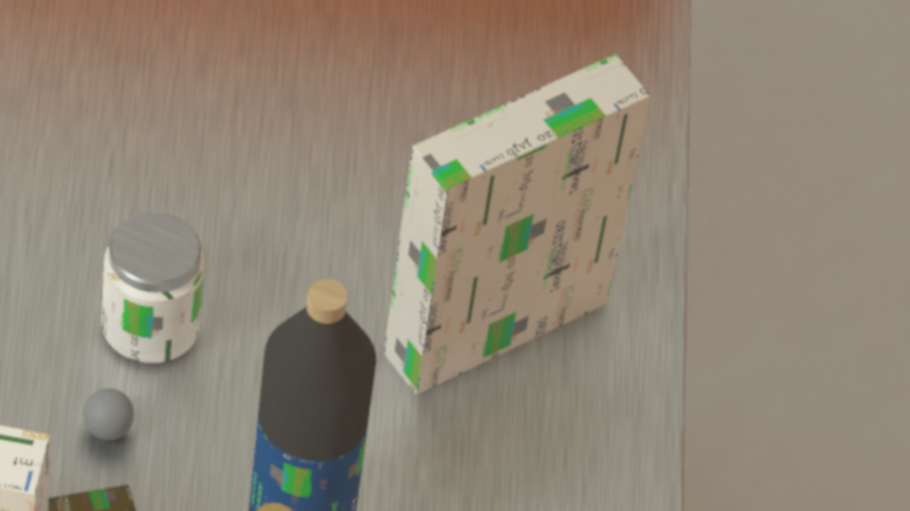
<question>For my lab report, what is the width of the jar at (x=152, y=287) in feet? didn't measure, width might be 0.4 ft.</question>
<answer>0.3</answer>
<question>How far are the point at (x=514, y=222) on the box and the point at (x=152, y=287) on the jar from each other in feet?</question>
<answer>1</answer>
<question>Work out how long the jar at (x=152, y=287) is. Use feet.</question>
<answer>0.4</answer>
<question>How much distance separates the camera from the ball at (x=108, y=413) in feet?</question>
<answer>11.4</answer>
